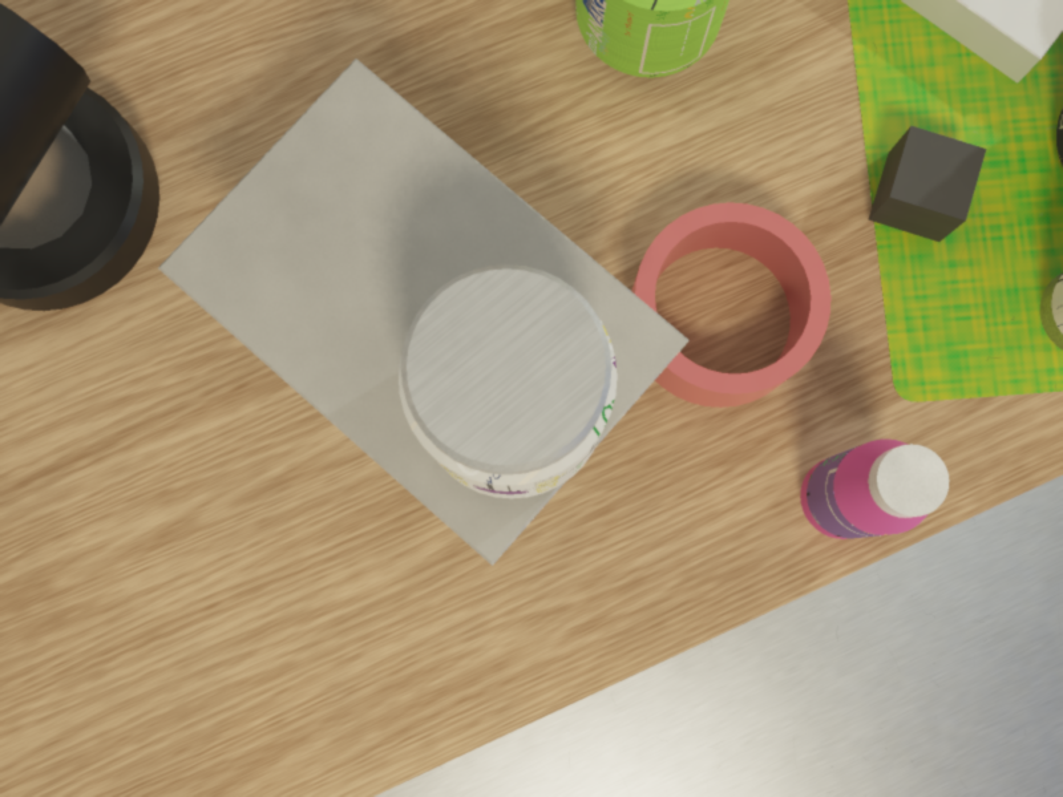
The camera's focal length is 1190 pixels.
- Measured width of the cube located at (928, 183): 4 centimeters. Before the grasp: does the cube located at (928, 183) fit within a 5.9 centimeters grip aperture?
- Yes
